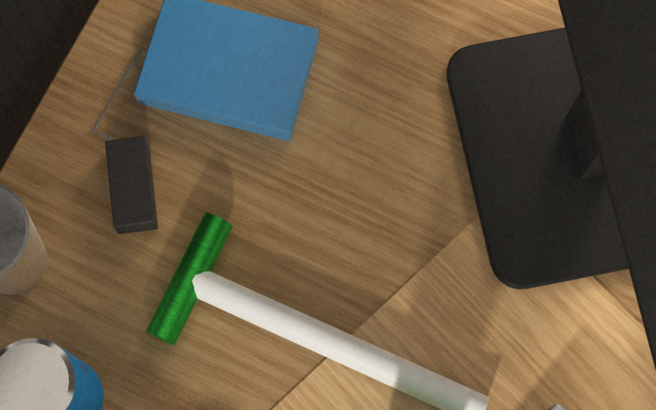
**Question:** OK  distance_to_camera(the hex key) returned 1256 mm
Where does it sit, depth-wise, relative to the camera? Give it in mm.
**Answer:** 1256

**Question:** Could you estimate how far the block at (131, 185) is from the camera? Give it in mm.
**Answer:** 1203

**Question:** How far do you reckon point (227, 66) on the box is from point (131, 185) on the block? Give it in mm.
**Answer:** 155

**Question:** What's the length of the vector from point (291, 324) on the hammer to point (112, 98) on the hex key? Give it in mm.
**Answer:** 305

